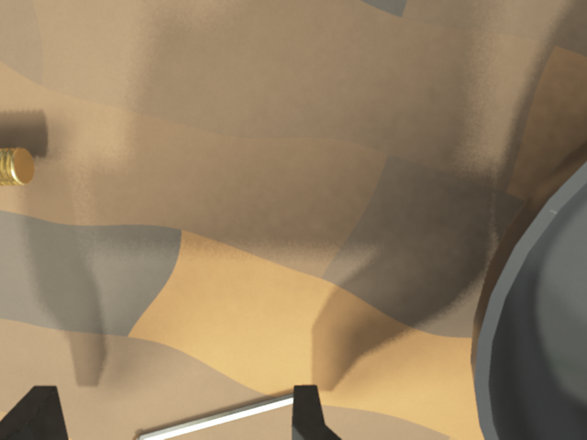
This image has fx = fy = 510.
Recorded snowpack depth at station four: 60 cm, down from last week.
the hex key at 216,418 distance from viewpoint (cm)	16
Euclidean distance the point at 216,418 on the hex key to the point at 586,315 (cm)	12
